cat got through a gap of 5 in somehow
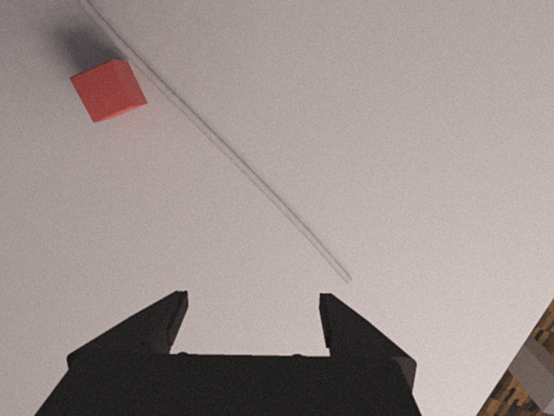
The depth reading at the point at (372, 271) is 13 in.
